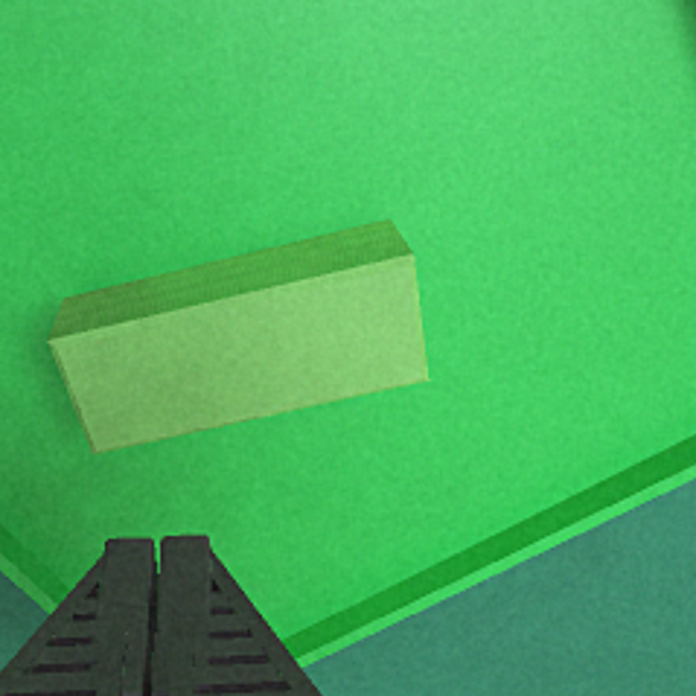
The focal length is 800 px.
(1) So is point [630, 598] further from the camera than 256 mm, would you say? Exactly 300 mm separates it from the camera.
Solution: yes
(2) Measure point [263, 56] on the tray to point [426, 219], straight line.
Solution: ~58 mm
